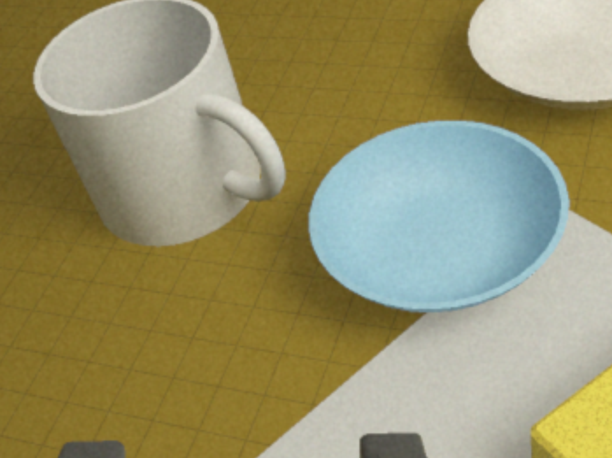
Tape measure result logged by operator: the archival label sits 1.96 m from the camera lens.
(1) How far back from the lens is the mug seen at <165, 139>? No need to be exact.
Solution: 0.41 m.
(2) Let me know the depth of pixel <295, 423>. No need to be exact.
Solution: 0.37 m.
